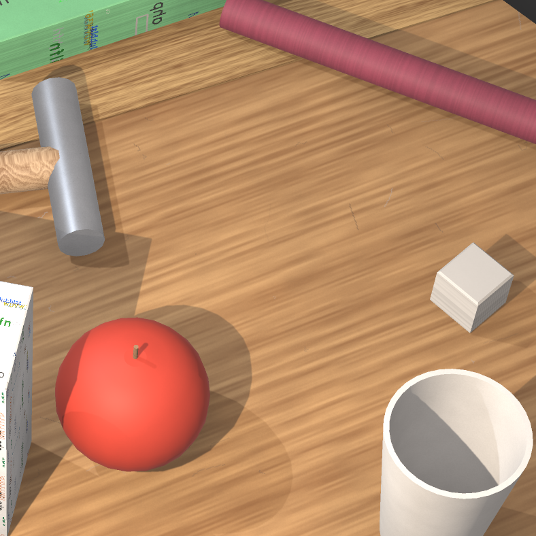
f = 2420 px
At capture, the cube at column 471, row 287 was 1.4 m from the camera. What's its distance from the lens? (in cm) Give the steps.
Depth = 140.0 cm, as given
There's nothing to calculate: the depth is 140.0 cm.
